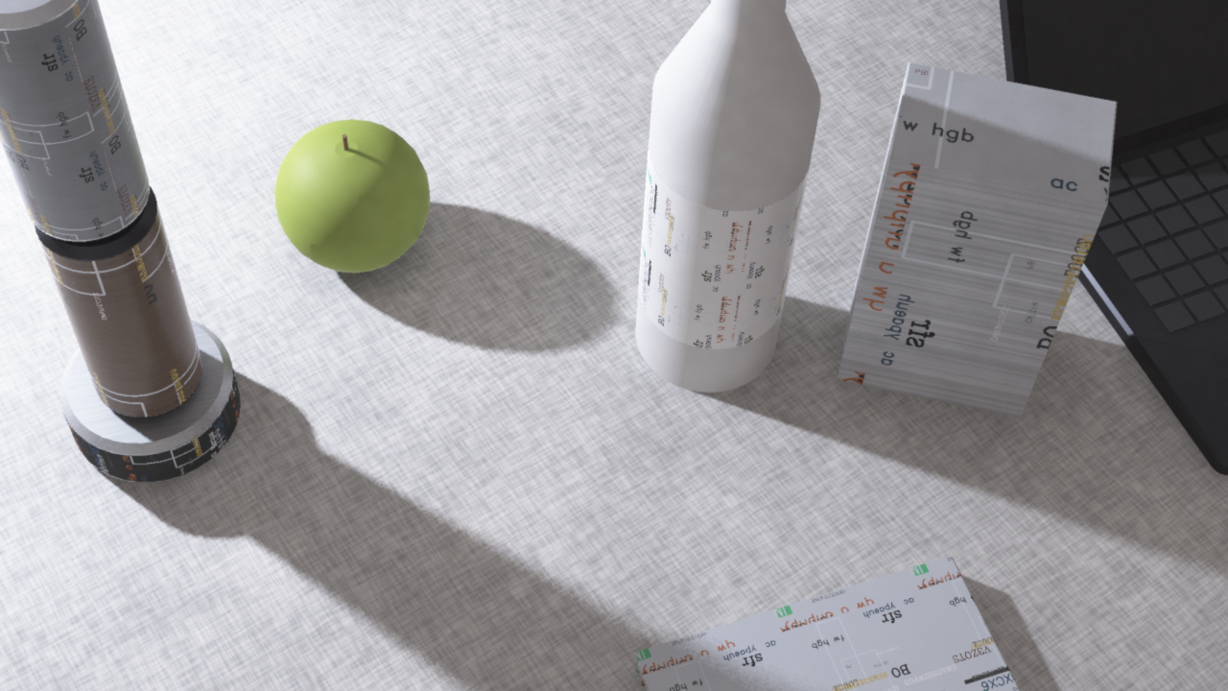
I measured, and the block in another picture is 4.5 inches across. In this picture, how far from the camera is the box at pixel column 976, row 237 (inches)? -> Around 32.2 inches
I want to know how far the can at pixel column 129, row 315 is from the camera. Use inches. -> Around 31.3 inches
